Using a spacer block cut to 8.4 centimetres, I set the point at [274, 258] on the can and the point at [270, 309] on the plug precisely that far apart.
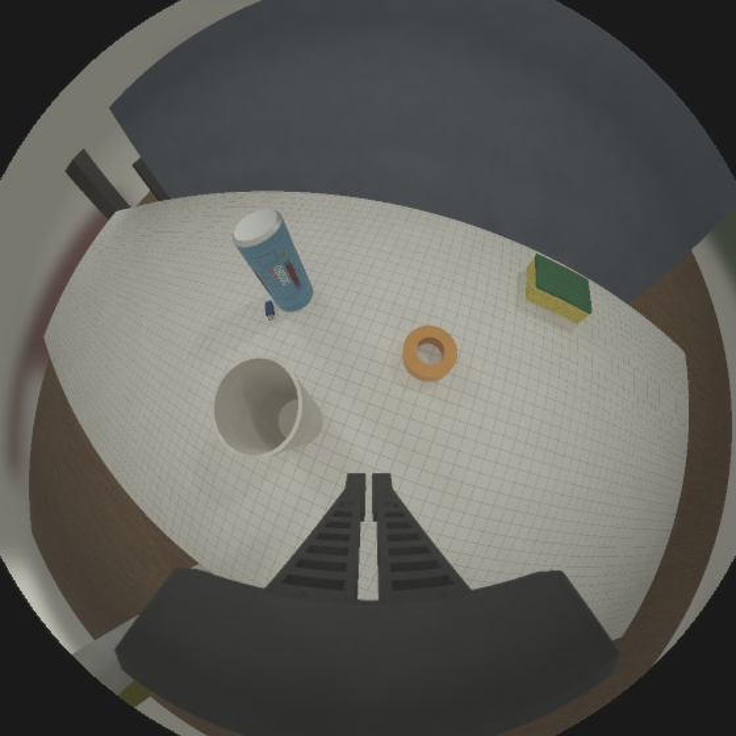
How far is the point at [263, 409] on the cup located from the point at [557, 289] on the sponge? 30.5 centimetres
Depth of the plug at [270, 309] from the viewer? 24.8 centimetres
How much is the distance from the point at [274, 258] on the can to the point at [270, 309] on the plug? 8.4 centimetres
